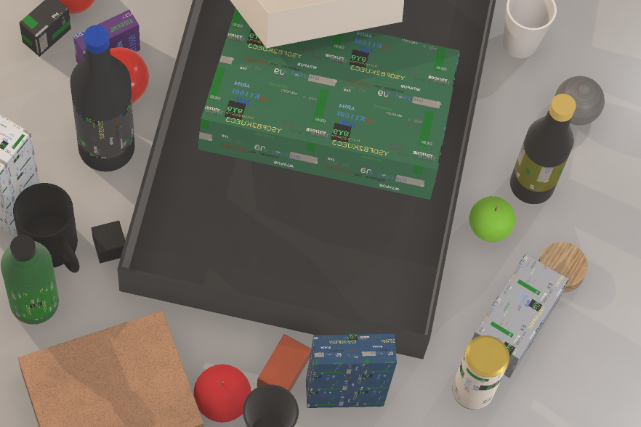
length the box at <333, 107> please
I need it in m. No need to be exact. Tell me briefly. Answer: Probably 0.3 metres.
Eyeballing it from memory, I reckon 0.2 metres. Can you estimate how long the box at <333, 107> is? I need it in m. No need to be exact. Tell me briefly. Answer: Probably 0.3 metres.
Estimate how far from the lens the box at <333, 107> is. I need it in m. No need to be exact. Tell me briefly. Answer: The box at <333, 107> sits about 2.4 metres away.
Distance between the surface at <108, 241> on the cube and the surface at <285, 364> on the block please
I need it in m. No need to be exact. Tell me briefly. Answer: Roughly 0.3 metres.
